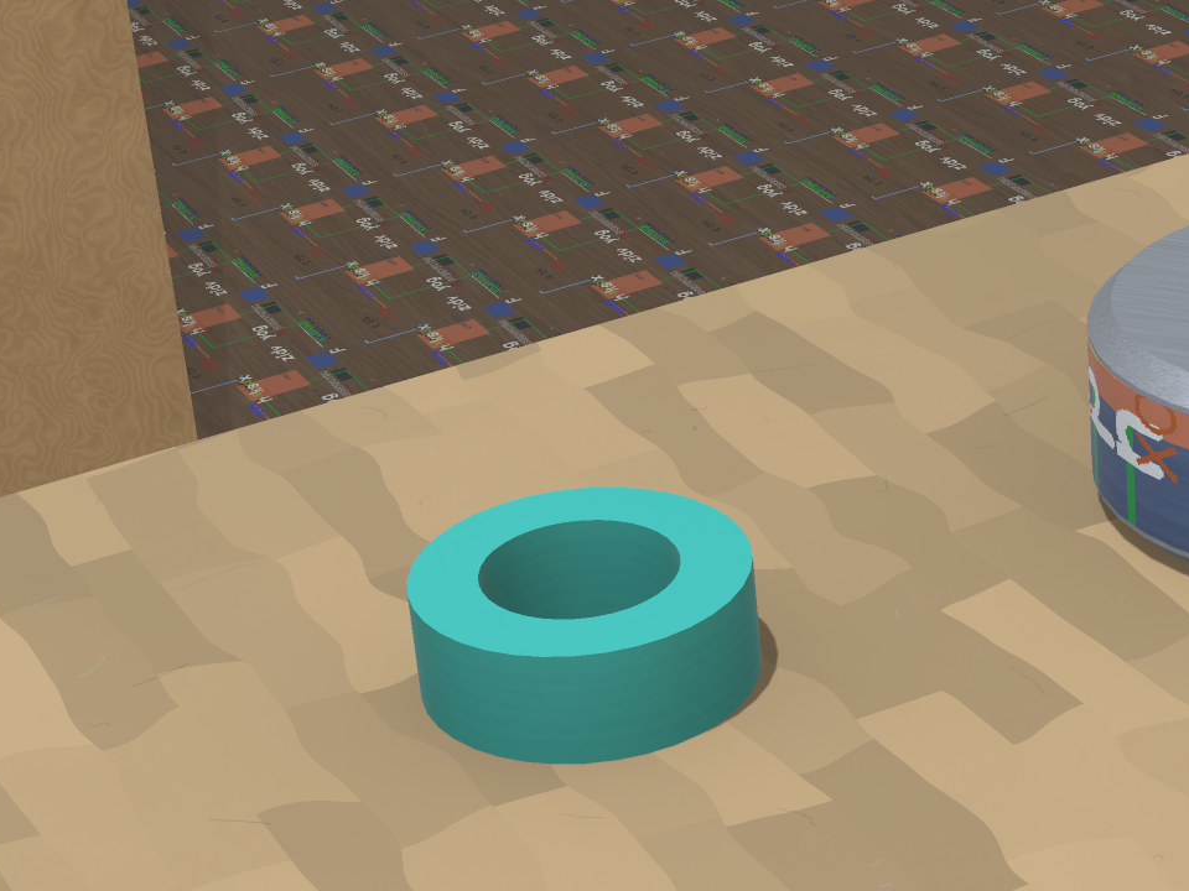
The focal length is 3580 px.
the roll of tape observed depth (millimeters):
539
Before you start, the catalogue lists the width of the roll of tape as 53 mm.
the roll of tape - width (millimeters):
53
